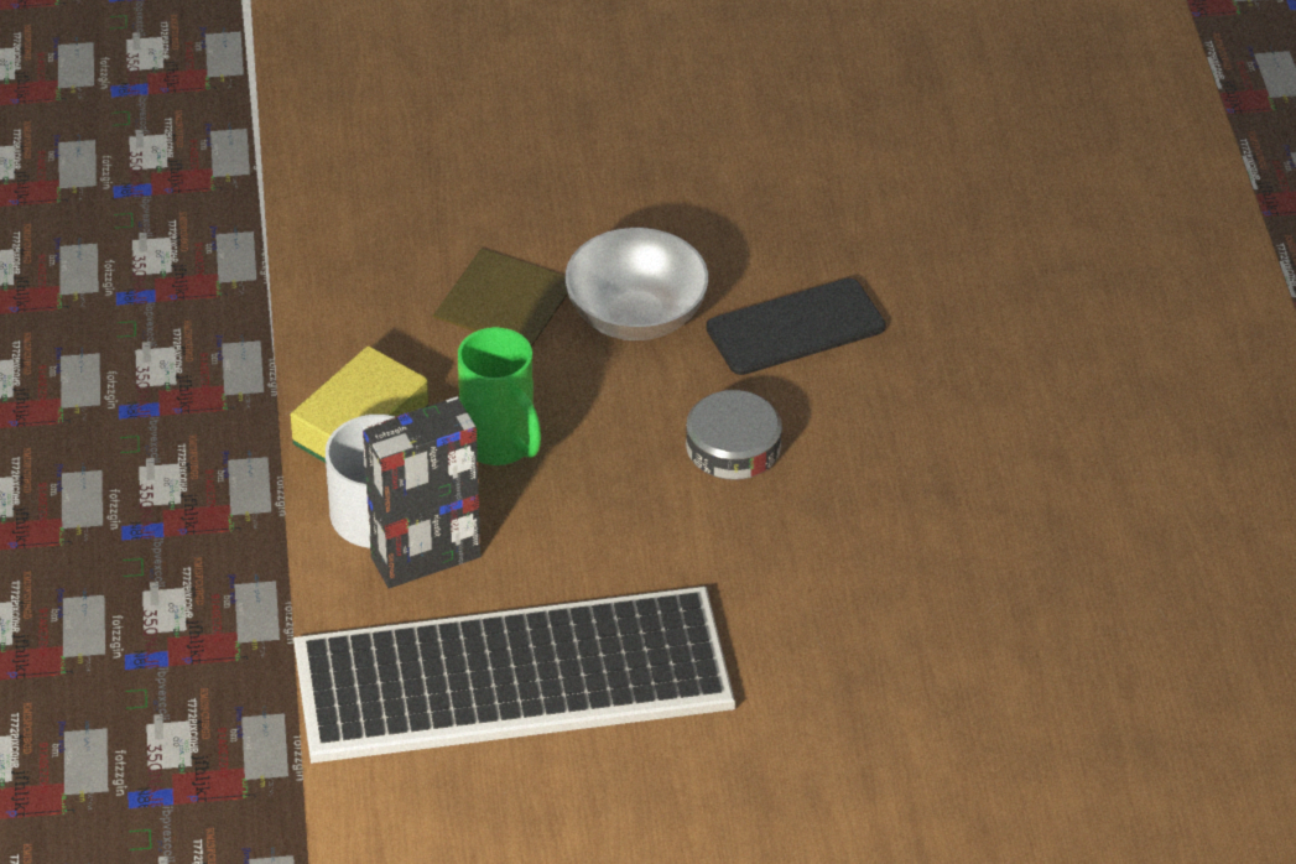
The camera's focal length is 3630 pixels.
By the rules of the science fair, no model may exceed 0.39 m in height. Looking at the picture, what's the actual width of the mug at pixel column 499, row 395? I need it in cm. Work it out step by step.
Depth ~ 319.3 cm
Opposite edges: (459, 400), (531, 392)
Apparent size = sqrt((531 - 459)**2 + (400 - 392)**2) = 72 px
Real size = depth * apparent size / focal length = 319.3 * 72 / 3630 = 6.3 cm
